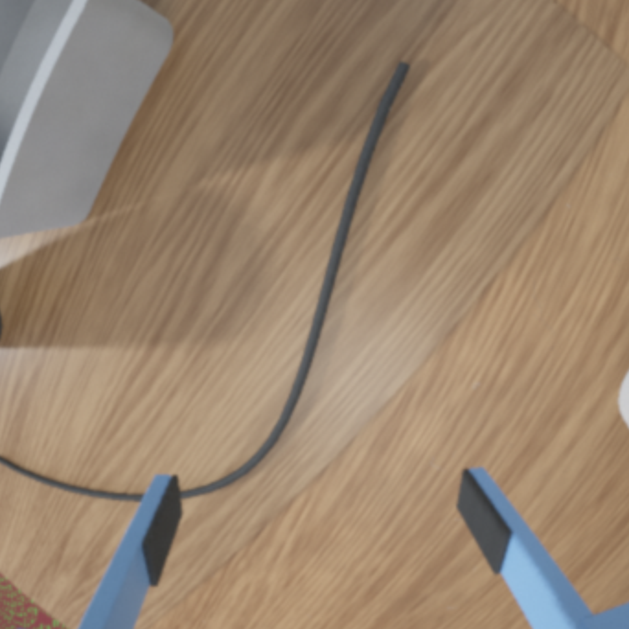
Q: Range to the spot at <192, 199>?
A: 9.1 inches
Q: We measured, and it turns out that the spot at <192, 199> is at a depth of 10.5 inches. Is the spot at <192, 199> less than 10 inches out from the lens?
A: no
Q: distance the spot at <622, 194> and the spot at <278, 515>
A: 12.8 inches
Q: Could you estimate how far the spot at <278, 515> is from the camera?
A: 12.7 inches
